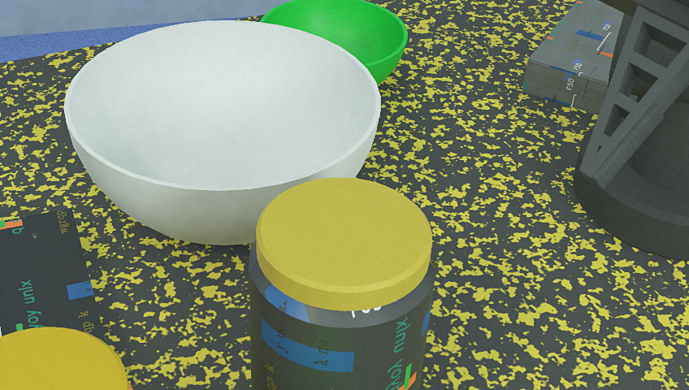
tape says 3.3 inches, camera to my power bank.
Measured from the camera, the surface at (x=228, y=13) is 106 inches away.
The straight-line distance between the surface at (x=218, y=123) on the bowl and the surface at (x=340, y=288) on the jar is 11.8 inches.
